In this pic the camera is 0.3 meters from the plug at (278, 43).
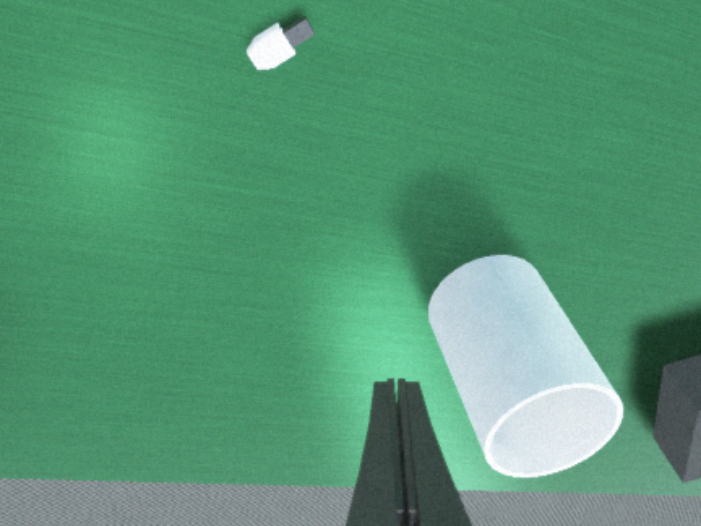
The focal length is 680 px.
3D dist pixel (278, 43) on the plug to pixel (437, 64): 0.08 meters.
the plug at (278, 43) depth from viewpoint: 0.3 meters.
